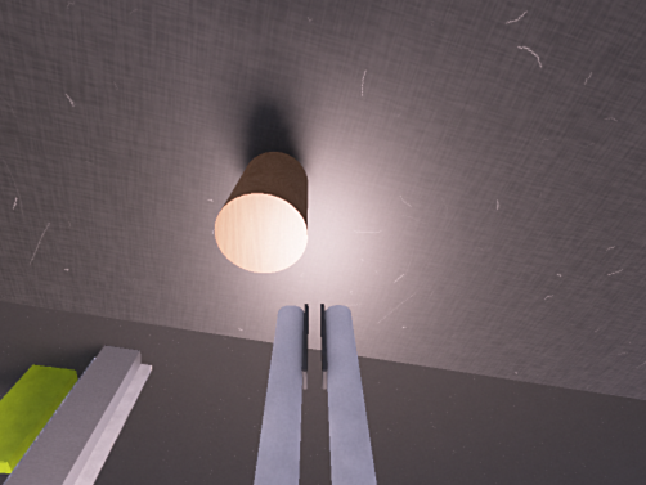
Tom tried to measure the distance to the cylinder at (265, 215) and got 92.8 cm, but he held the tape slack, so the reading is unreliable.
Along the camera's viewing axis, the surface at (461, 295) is 33.2 cm out.
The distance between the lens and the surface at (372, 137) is 23.9 cm.
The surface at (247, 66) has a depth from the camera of 20.9 cm.
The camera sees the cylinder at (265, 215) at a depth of 17.6 cm.
